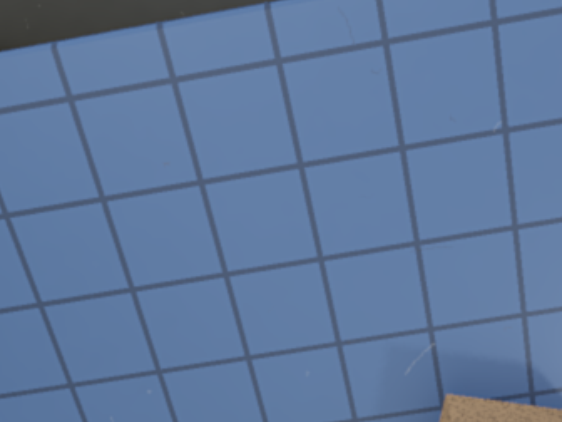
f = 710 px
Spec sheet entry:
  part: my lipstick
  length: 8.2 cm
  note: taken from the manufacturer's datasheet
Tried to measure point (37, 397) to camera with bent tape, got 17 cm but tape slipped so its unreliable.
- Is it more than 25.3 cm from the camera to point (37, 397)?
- Yes.
